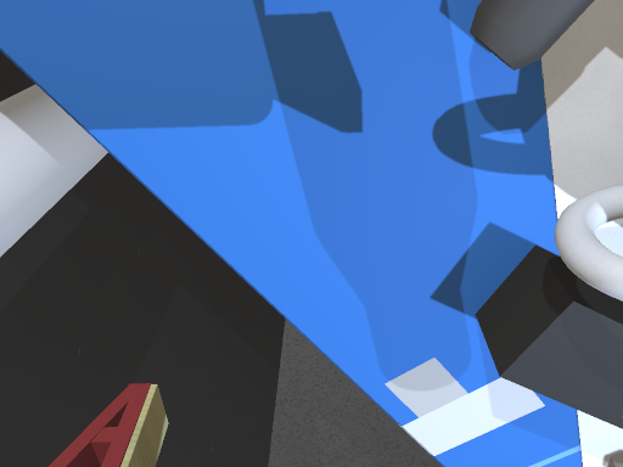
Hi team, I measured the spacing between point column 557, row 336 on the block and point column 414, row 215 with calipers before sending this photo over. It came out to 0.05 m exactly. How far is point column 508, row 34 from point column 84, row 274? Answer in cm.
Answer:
50.8 cm
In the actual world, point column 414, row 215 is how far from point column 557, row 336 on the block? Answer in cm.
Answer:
5 cm
